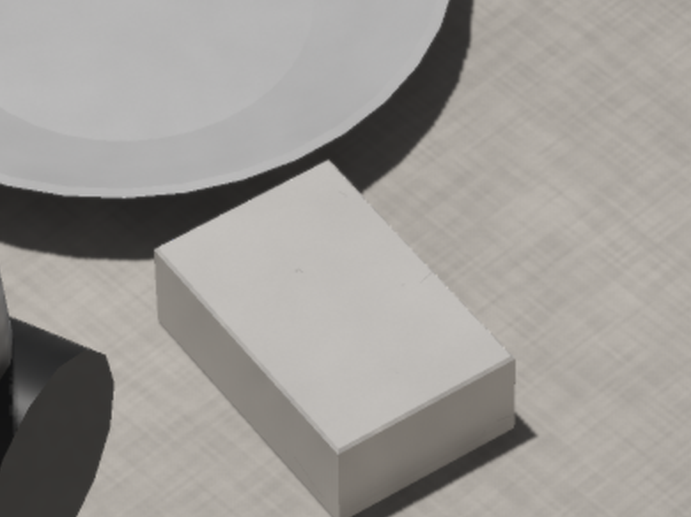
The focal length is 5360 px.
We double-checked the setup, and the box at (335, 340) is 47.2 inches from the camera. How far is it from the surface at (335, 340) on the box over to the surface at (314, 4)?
5 inches

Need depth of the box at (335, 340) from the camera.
47.2 inches

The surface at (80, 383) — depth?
42.7 inches

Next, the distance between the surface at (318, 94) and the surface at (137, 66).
1.8 inches

